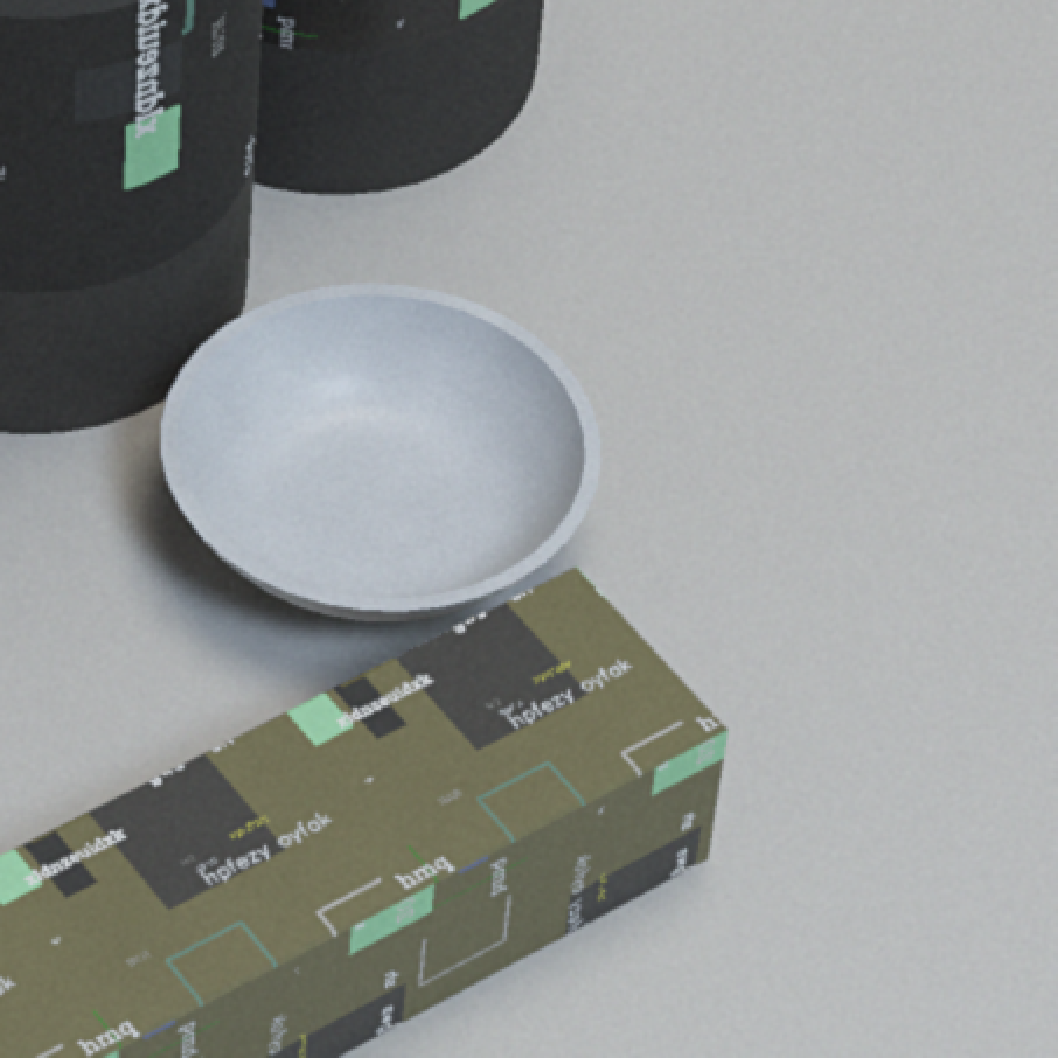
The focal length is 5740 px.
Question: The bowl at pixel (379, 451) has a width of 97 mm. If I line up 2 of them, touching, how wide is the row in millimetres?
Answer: 194

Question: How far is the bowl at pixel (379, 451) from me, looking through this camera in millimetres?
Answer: 1301

